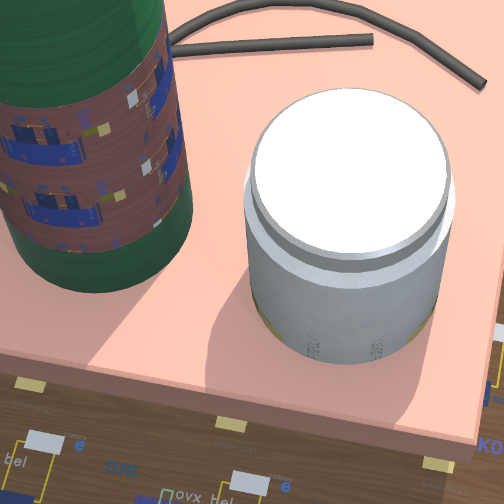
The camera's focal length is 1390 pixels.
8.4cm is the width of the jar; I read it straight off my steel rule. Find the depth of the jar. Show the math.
True size = 8.4 cm, as given
Endpoints: (244, 207), (447, 244)
Size in the image = √((447 - 244)² + (244 - 207)²) = 206 px
Depth = focal length · true size / size in the image = 1390 · 8.4 / 206 = 56.7 cm
